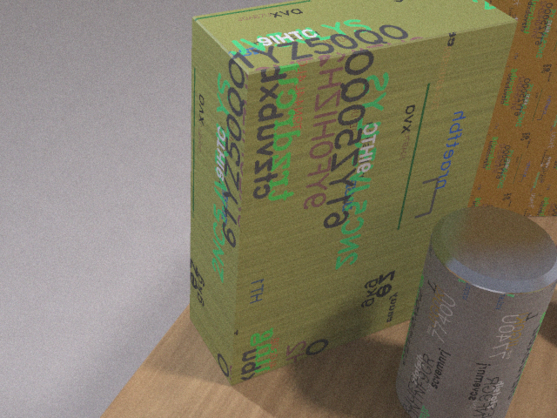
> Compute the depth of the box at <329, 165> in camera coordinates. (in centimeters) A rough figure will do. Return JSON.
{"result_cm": 41}
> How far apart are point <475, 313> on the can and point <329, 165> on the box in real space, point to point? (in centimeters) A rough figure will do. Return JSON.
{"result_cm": 10}
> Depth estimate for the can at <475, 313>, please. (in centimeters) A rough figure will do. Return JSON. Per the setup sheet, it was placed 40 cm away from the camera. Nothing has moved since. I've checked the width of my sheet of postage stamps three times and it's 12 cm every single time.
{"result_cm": 40}
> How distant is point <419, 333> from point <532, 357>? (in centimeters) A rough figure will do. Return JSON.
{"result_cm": 12}
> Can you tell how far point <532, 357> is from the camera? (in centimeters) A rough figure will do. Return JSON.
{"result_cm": 52}
